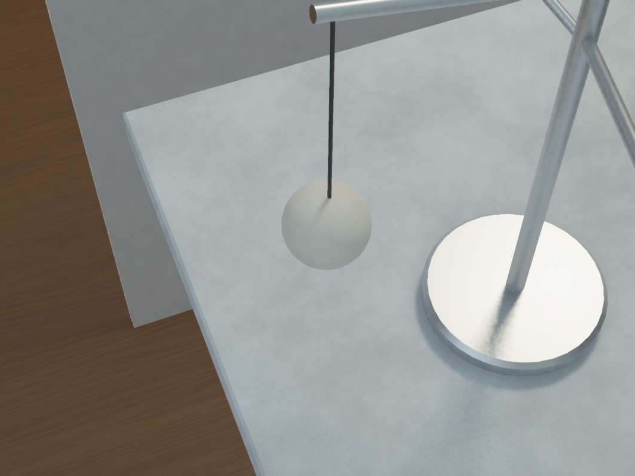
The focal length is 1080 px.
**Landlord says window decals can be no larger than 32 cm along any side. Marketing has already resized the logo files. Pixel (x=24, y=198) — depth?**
172.2 cm

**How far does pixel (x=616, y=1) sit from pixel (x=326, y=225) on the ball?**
40.3 cm

